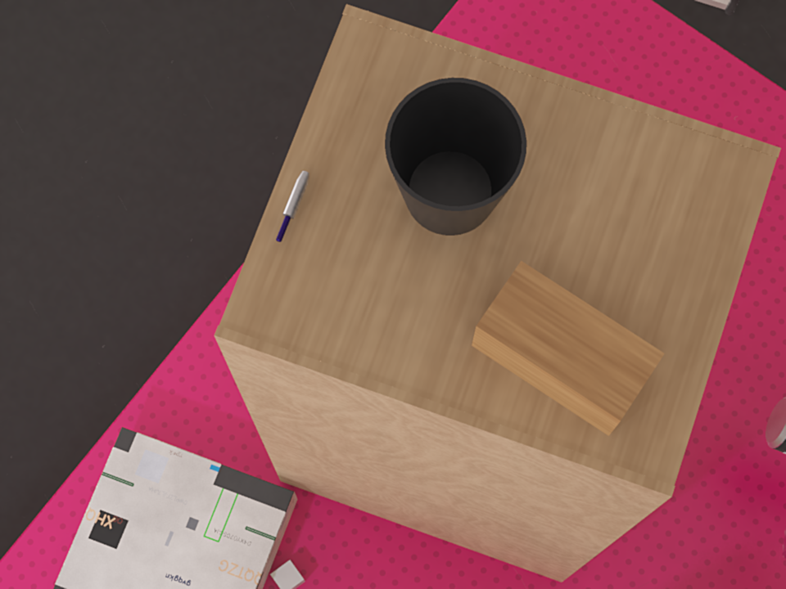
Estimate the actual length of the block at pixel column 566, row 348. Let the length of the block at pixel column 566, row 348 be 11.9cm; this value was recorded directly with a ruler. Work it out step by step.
True size ~ 11.9 cm, as given
So the length is 11.9 cm.
